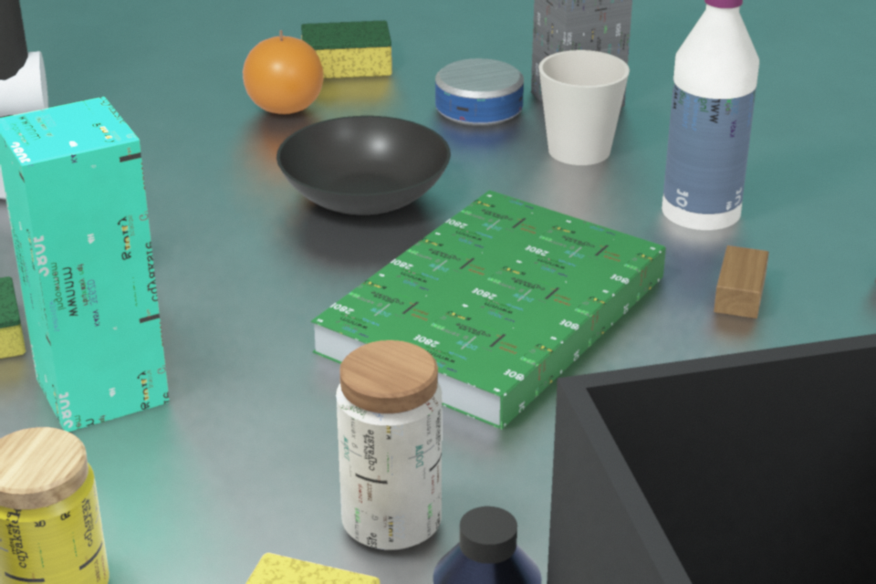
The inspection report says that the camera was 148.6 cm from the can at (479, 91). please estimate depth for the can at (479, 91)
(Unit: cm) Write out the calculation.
Distance from the camera ~ 148.6 cm (from the question)
There's nothing to calculate: the depth is 148.6 cm.
